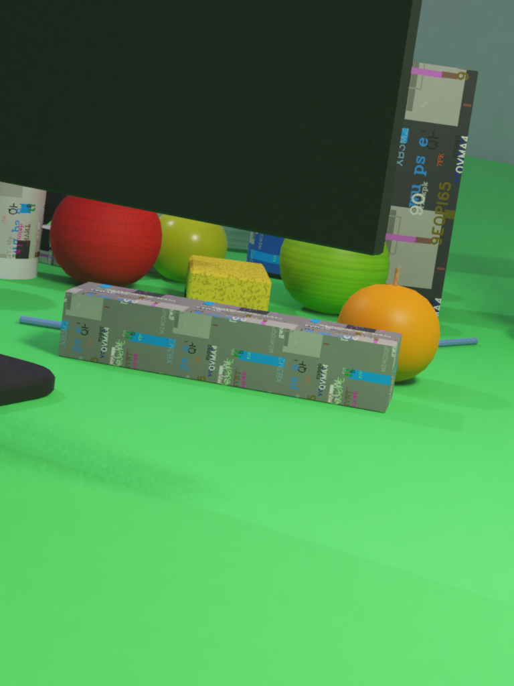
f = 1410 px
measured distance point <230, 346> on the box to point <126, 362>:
6 cm
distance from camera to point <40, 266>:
109 cm
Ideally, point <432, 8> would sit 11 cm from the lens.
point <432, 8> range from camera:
572 cm
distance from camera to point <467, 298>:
125 cm
